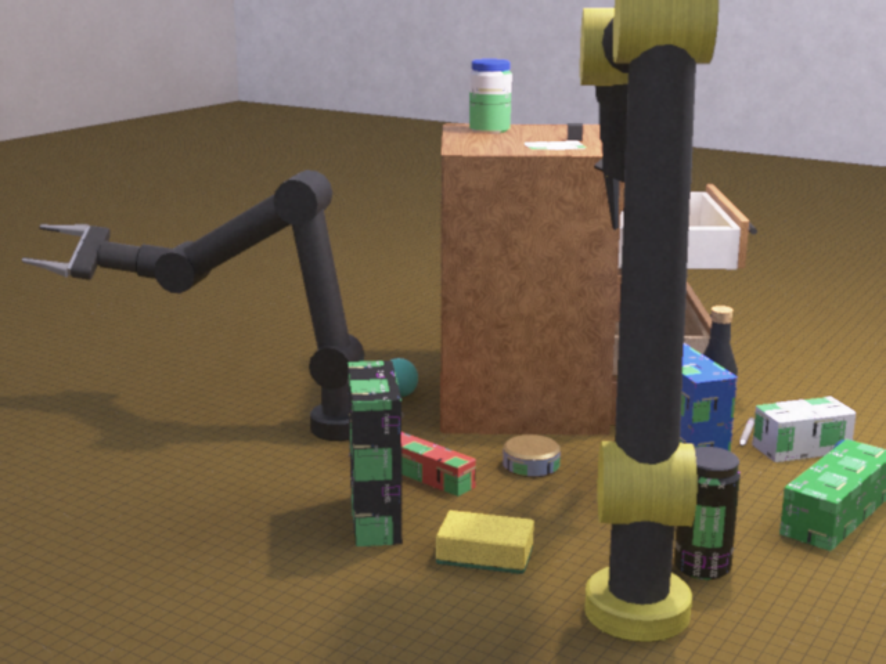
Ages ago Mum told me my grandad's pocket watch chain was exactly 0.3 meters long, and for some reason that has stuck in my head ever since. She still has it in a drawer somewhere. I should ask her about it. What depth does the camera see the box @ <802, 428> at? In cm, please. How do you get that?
Physical span ≈ 14.9 cm
Edges: (754, 435), (853, 423)
Span in pixels = sqrt((853 - 754)^2 + (435 - 423)^2) = 100 px
Focal length ≈ 1200 px
Distance = focal length * physical span / span in pixels = 1200 * 14.9 / 100 = 178.8 cm
